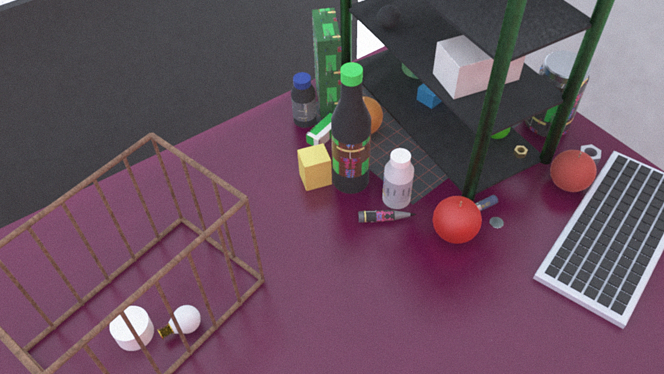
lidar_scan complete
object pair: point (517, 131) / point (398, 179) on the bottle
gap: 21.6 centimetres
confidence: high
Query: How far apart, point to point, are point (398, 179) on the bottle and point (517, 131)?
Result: 21.6 centimetres
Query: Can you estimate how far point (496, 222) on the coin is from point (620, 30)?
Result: Approx. 47.5 centimetres
